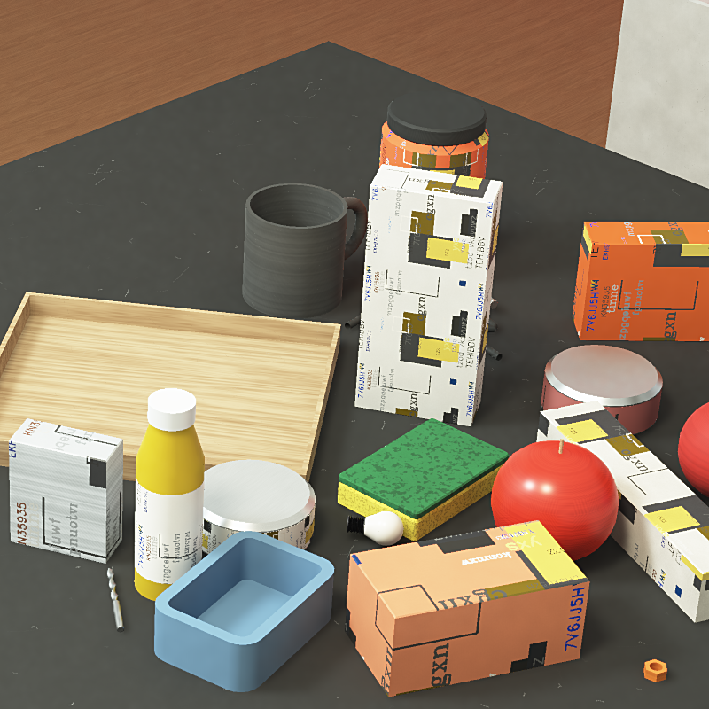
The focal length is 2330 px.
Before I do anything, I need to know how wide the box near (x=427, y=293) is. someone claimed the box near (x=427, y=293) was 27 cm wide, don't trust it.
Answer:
9 cm
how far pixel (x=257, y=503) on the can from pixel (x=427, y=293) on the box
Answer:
22 cm
